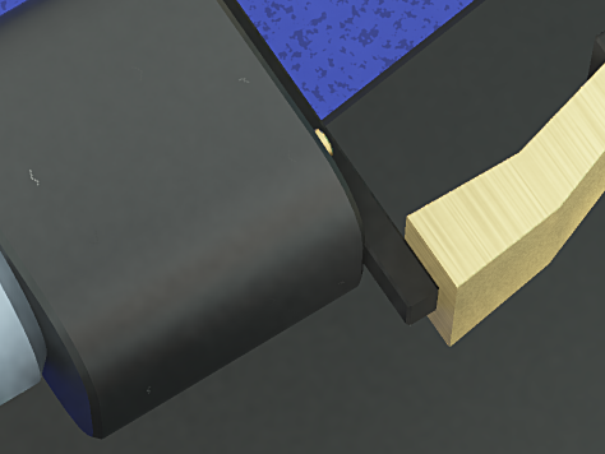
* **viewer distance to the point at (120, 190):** 23.6 inches
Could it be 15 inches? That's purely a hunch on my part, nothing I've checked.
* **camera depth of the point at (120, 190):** 23.6 inches
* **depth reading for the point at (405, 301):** 24 inches
